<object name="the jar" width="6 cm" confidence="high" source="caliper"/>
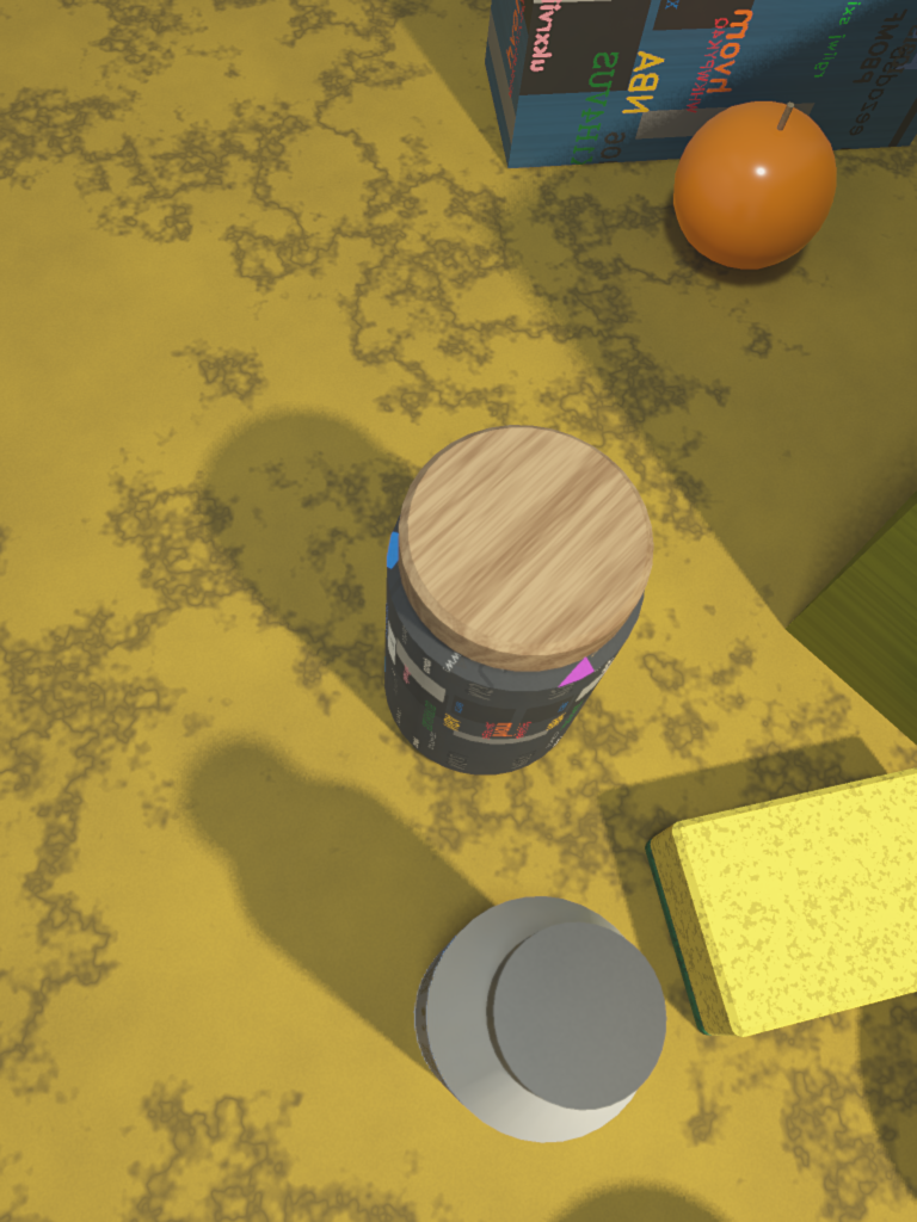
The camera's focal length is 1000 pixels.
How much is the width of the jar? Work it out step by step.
Physical span = 6.0 cm (from the question)
Answer: 6.0 cm
